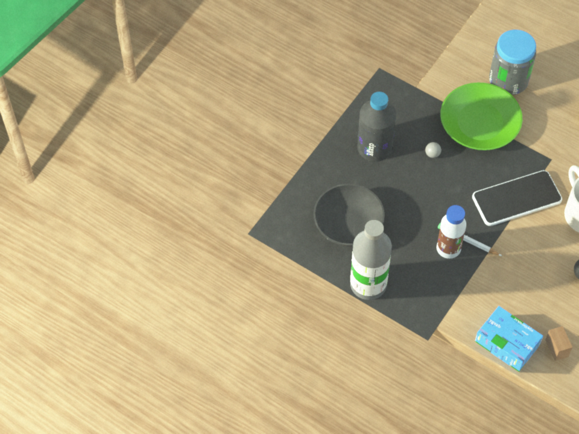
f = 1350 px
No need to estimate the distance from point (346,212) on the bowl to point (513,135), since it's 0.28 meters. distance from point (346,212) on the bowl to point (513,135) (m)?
Straight line: 0.28 meters.

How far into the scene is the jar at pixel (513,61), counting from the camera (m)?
The camera is 2 meters from the jar at pixel (513,61).

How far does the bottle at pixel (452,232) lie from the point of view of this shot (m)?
It's 1.87 meters away.

